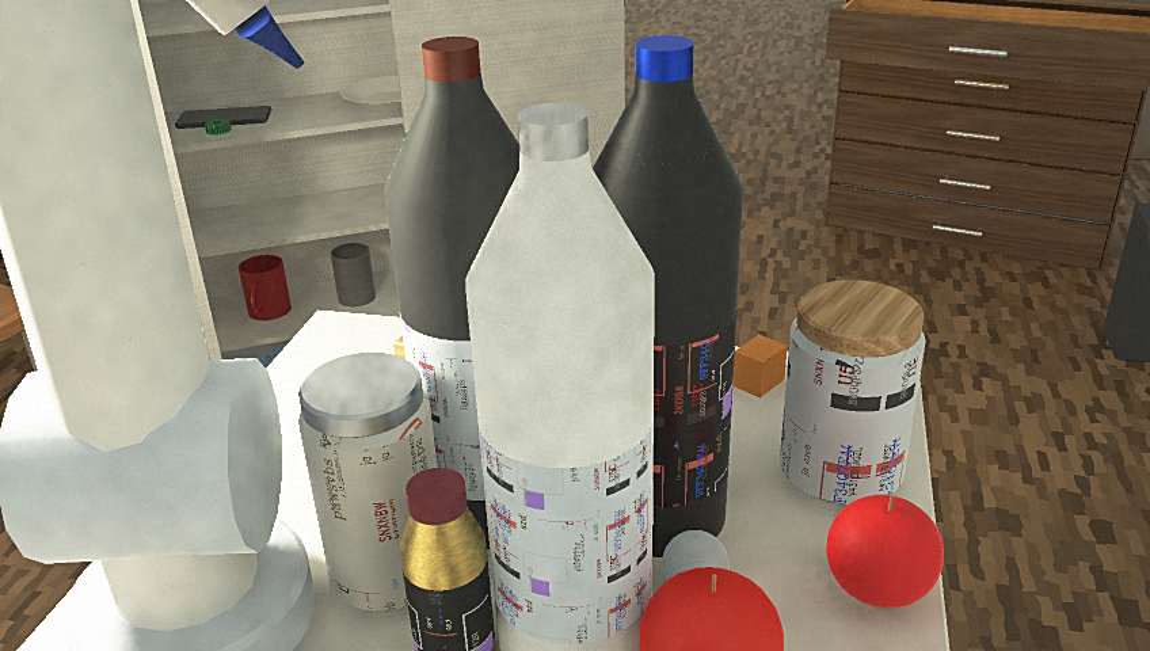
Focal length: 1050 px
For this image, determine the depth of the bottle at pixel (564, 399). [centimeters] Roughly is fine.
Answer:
47
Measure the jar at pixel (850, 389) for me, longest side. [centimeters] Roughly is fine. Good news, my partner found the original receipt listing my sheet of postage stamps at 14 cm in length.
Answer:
15
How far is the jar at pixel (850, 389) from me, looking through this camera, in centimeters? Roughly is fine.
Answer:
64
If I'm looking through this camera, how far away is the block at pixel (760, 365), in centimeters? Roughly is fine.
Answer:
79
